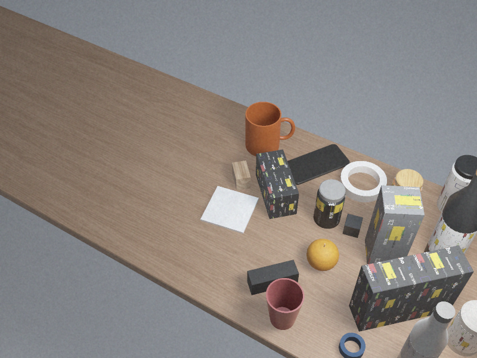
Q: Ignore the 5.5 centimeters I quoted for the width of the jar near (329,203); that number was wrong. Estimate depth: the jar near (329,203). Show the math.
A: Real span ≈ 5.9 cm
Edge pixels: (316, 201), (343, 206)
Span in pixels = √((343 − 316)² + (206 − 201)²) = 27 px
Focal length ≈ 550 px
Distance = focal length × real span / span in pixels = 550 × 5.9 / 27 = 120.2 cm
